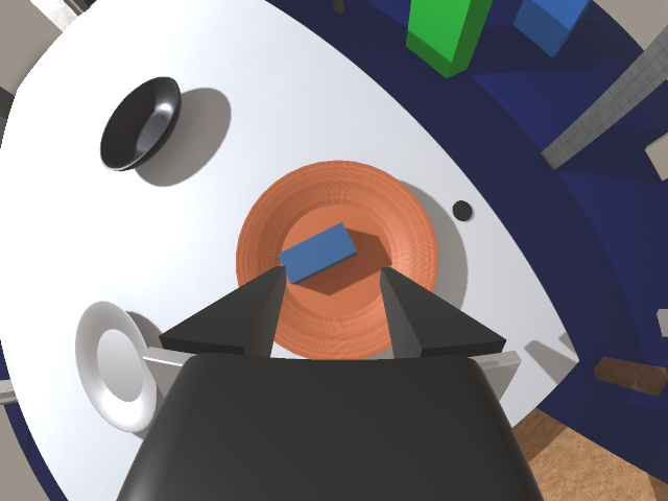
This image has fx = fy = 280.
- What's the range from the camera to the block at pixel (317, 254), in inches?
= 9.8
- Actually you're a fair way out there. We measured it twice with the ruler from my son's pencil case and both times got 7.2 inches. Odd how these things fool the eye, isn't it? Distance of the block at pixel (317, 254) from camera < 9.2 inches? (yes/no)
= Yes.
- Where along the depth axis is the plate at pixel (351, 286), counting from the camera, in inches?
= 7.6
